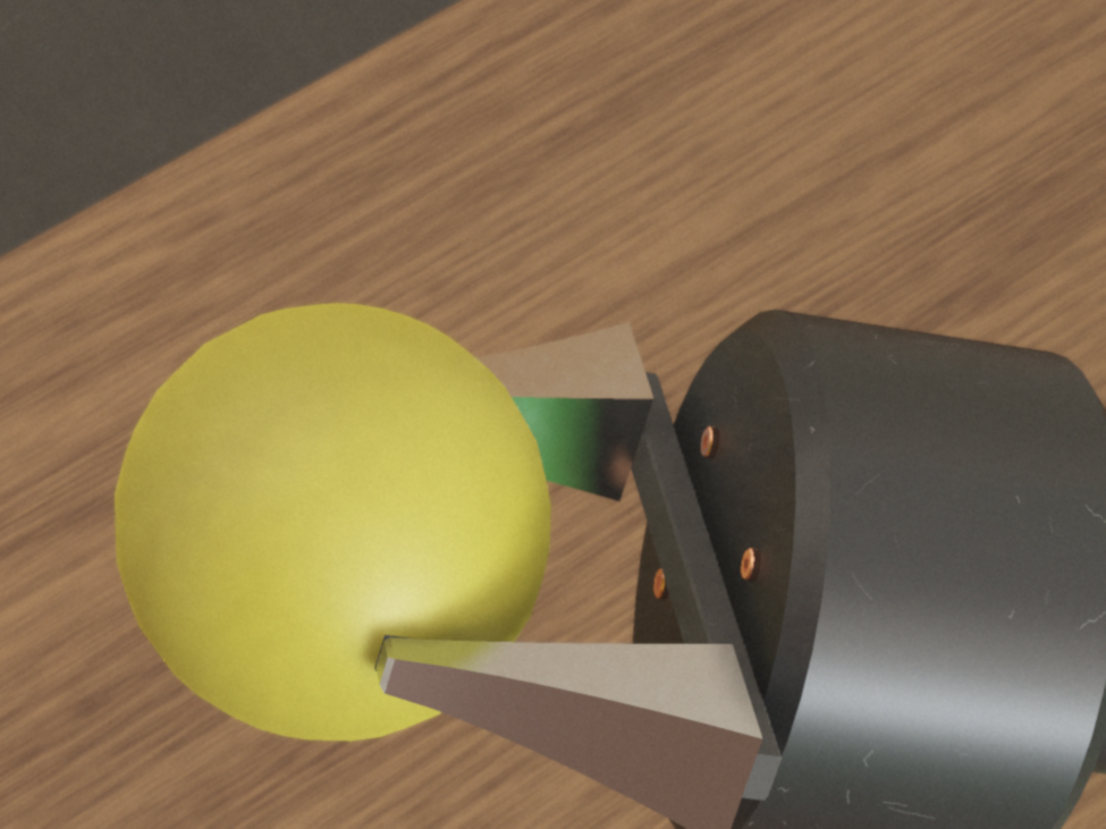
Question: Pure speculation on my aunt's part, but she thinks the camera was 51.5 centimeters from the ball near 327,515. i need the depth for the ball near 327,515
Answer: 68.2 centimeters

